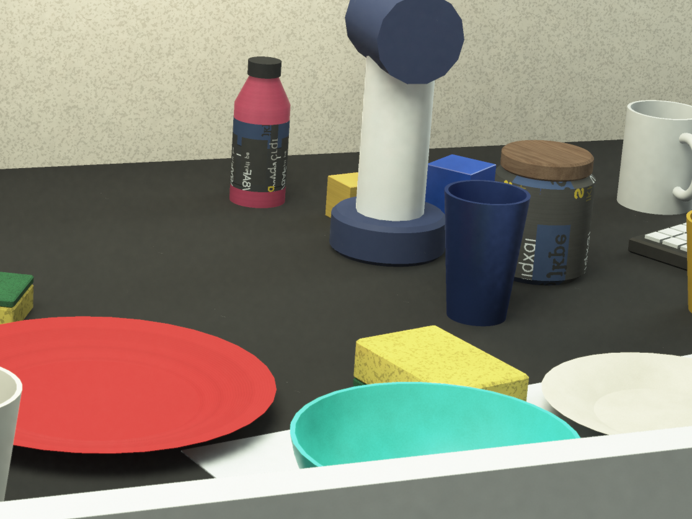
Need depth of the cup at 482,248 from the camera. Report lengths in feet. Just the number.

5.3

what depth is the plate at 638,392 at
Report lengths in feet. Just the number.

5

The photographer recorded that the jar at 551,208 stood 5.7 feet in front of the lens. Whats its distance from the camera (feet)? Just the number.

5.7

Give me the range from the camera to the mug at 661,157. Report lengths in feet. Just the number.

6.5

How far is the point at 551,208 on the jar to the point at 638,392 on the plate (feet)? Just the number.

0.8

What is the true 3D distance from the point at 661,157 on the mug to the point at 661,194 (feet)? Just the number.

0.1

